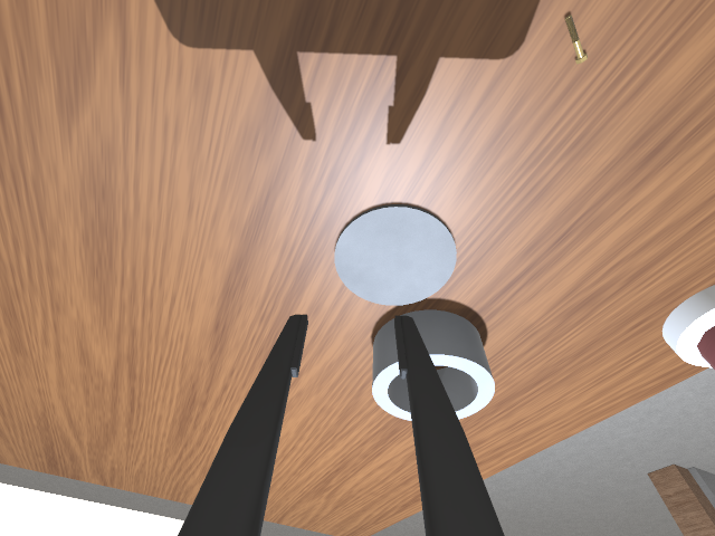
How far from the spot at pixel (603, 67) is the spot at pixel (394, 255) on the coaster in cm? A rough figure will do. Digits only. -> 16
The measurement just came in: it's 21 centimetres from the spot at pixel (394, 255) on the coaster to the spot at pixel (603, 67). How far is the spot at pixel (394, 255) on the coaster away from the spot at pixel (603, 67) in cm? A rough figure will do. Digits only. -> 21
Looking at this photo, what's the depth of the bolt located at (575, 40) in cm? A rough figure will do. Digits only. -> 21
